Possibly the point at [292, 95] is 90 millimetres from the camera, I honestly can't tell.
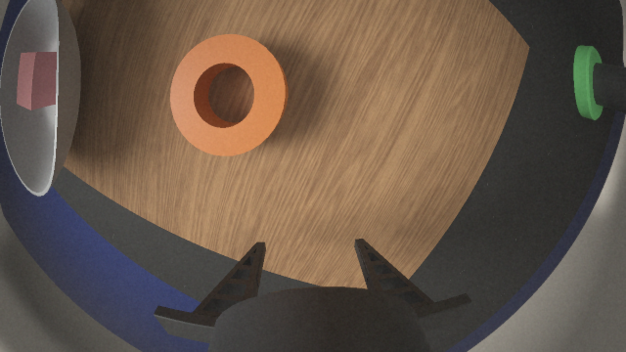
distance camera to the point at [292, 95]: 116 millimetres.
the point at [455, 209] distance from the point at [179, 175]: 200 millimetres.
